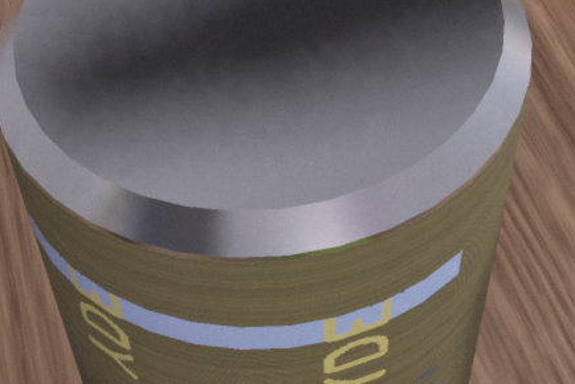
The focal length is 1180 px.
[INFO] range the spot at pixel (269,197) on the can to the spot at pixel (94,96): 2.9 centimetres
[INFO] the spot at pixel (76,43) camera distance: 16.1 centimetres
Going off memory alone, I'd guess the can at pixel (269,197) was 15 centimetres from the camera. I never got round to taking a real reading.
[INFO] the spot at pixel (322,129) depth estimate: 14.9 centimetres
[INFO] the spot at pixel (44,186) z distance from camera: 15 centimetres
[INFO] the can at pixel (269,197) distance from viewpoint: 14.3 centimetres
